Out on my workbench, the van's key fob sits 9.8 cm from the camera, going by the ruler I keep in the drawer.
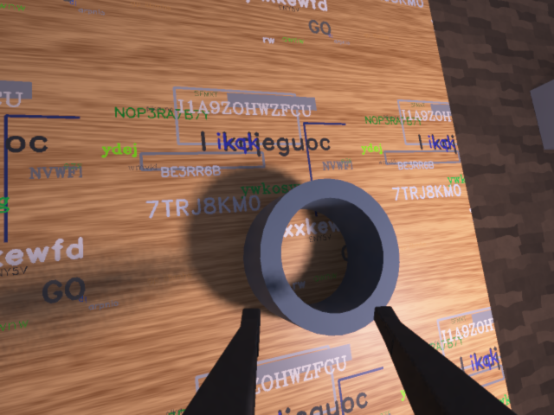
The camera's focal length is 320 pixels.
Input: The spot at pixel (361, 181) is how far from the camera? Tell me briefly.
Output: About 28.3 cm.
